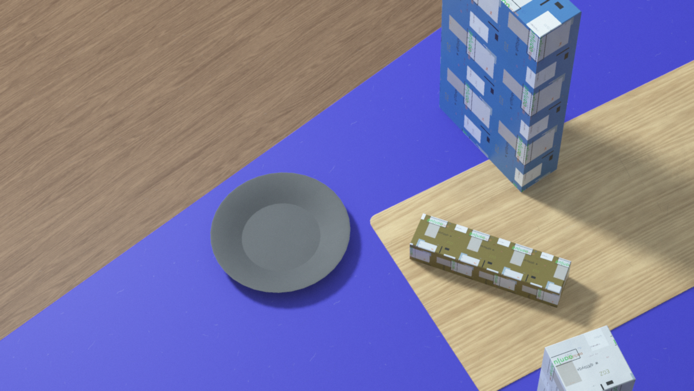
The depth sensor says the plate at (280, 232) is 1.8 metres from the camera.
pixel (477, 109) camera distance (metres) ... 1.8
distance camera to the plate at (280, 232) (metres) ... 1.8
